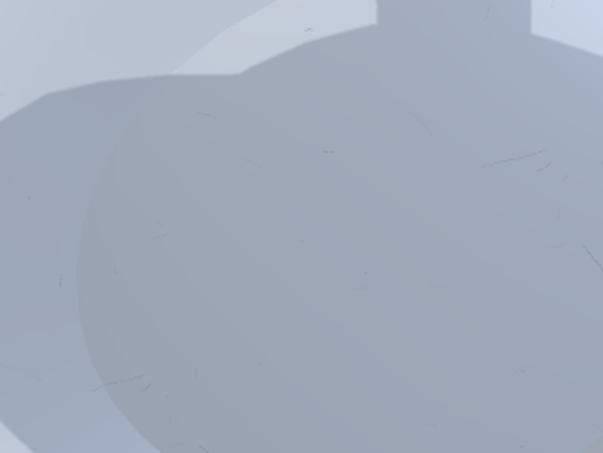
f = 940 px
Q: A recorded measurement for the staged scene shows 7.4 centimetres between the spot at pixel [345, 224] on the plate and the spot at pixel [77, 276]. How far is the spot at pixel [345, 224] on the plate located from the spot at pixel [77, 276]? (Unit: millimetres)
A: You said it's 74 millimetres.
